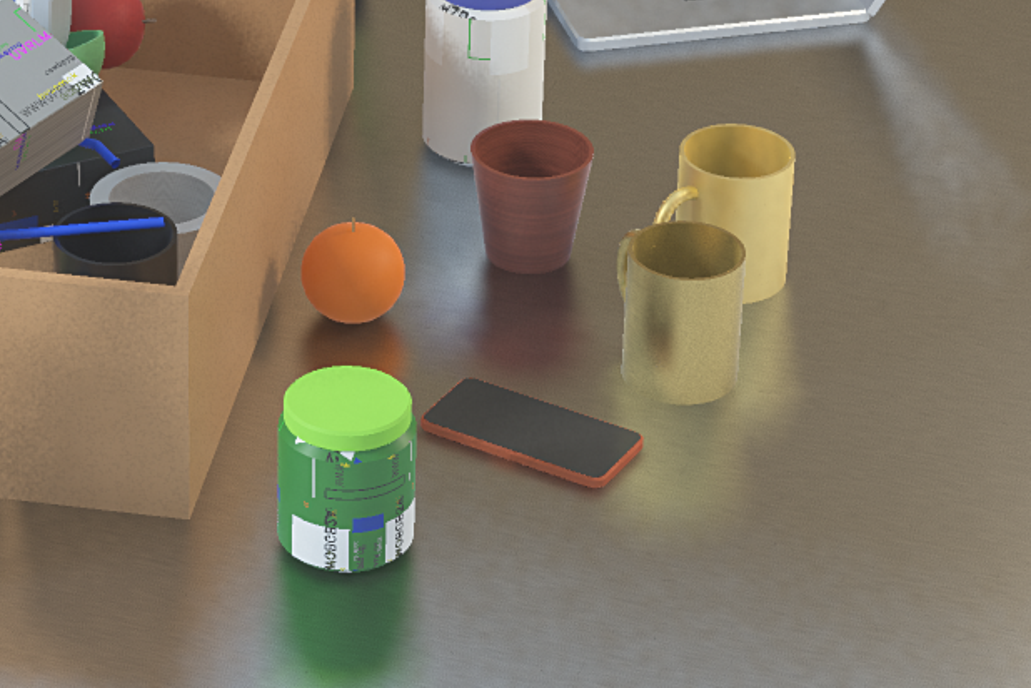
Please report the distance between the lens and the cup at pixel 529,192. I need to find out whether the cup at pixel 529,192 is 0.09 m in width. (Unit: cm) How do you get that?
Physical size: about 7.4 cm
Edges: (477, 196), (583, 196)
Size in the image = 583 - 477 = 106 px
Focal length: about 4300 px
Distance = focal length * physical size / size in the image = 4300 * 7.4 / 106 = 300.2 cm
